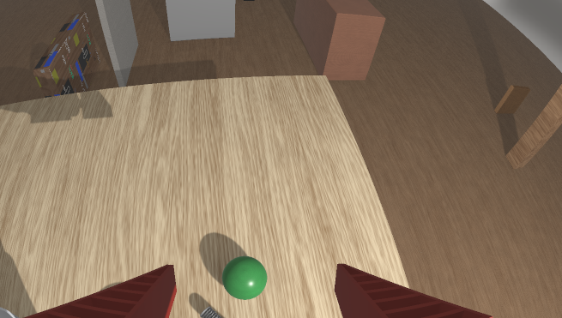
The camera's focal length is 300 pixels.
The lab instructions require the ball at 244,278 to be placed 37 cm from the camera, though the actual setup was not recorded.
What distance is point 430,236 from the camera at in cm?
116
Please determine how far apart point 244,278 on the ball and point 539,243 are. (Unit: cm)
169
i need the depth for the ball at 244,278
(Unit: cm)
34
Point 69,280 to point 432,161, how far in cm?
153
